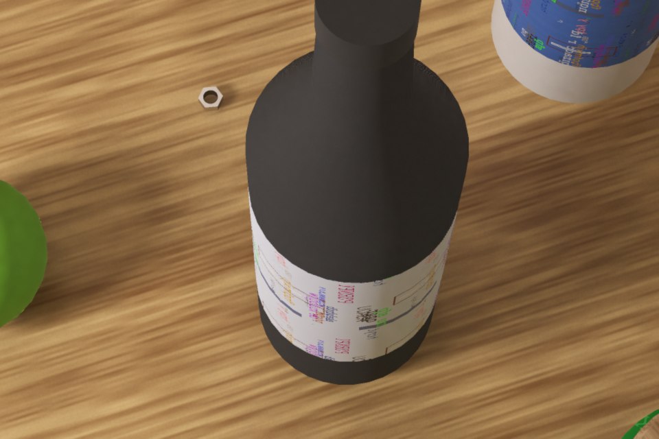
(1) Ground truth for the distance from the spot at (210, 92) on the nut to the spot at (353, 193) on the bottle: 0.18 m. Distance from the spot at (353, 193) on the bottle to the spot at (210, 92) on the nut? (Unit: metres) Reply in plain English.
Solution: Between the spot at (210, 92) on the nut and the spot at (353, 193) on the bottle, the distance is 0.18 m.
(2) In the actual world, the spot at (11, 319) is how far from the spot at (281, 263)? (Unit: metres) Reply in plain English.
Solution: The vector from the spot at (11, 319) to the spot at (281, 263) has a length of 0.116 m.
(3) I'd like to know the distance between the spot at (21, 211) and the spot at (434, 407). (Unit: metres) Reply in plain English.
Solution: The segment joining the spot at (21, 211) and the spot at (434, 407) has a length of 0.139 m.
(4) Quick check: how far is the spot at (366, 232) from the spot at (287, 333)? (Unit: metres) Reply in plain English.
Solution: The 3D distance between the spot at (366, 232) and the spot at (287, 333) comes to 0.106 m.
